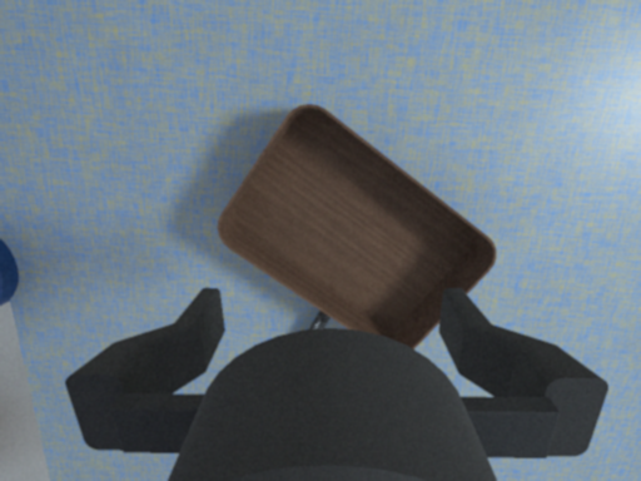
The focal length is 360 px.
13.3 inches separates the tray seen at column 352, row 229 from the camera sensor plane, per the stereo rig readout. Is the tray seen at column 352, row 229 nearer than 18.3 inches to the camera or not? Yes.
